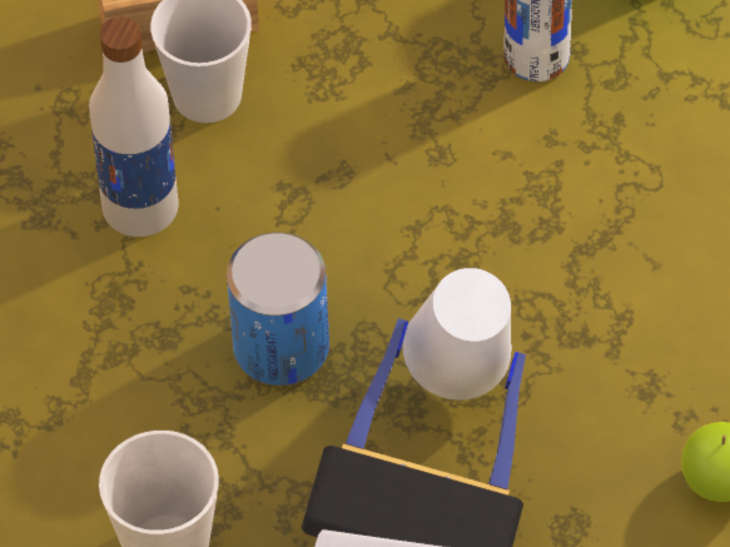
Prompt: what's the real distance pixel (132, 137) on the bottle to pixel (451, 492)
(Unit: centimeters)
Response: 37 centimeters

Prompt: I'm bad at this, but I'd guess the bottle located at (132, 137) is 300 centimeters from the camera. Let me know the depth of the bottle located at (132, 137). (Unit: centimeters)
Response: 322 centimeters

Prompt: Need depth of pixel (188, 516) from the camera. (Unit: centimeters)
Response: 319 centimeters

